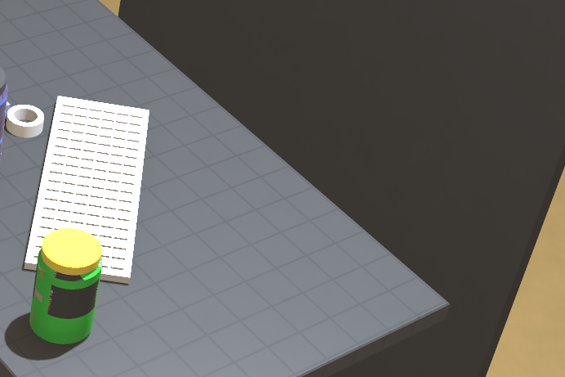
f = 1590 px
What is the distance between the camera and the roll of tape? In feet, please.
7 ft
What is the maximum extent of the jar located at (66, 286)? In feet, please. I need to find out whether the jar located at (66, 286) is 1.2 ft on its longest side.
0.4 ft
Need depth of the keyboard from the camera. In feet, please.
6.9 ft
